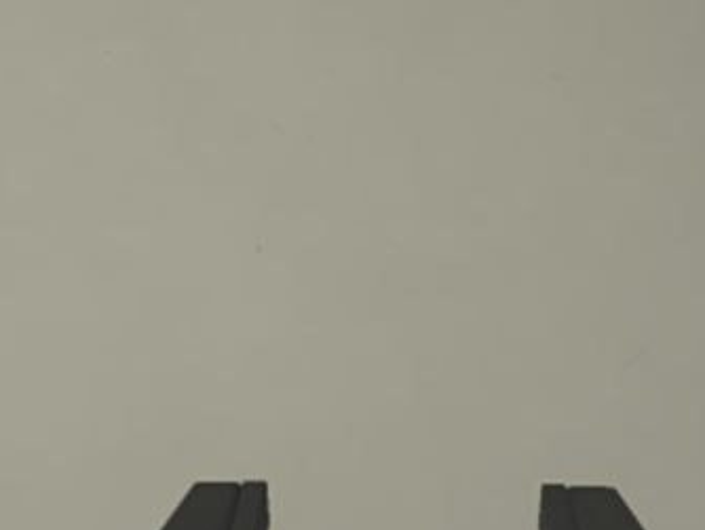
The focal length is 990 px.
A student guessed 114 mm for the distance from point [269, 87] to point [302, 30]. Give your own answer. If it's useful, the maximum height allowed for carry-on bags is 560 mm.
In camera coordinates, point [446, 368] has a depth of 326 mm.
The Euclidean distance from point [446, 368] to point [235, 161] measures 113 mm.
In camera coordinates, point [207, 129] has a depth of 377 mm.
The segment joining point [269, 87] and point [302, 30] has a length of 32 mm.
